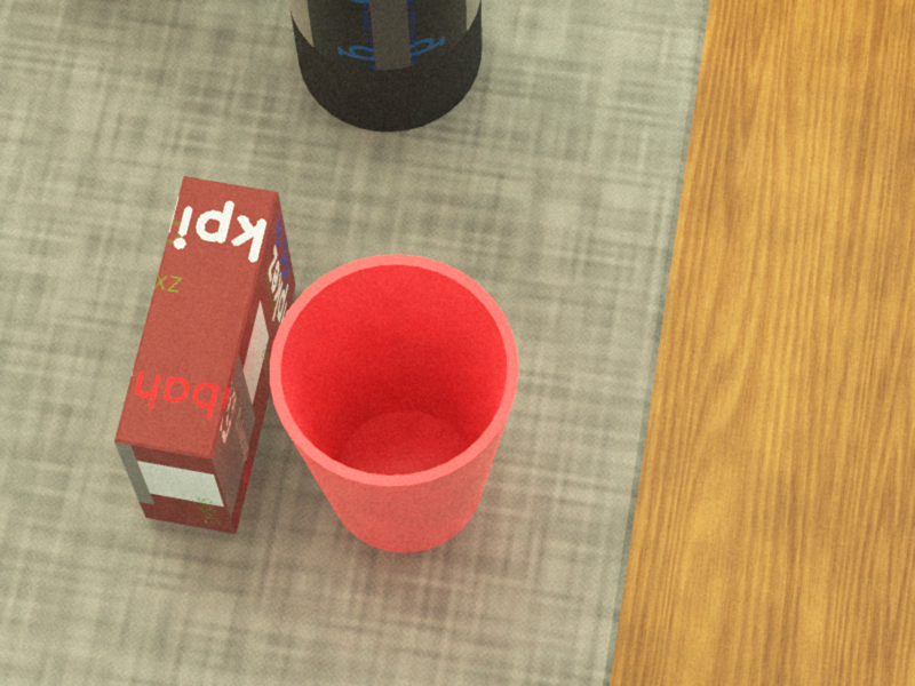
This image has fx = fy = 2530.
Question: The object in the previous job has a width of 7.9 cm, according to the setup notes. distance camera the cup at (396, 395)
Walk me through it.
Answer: Actual size: about 6.6 cm
Opposite edges: (271, 359), (500, 435)
Size in the image = sqrt((500 - 271)^2 + (435 - 359)^2) = 241 px
Depth = focal length * actual size / size in the image = 2530 * 6.6 / 241 = 69.3 cm
